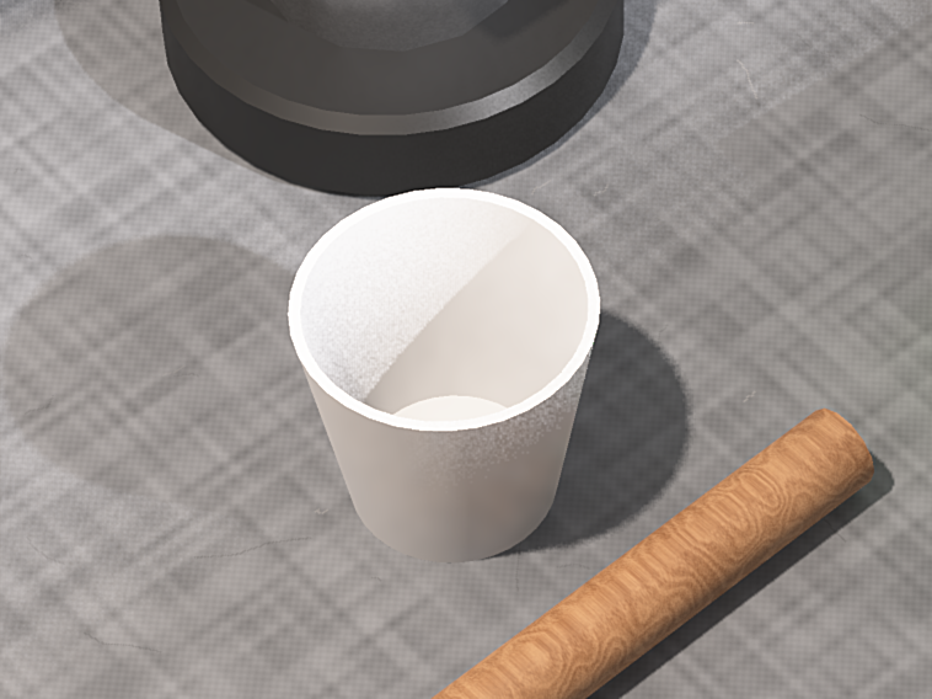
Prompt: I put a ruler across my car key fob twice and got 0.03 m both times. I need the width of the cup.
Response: 0.08 m

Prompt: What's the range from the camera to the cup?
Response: 1.37 m

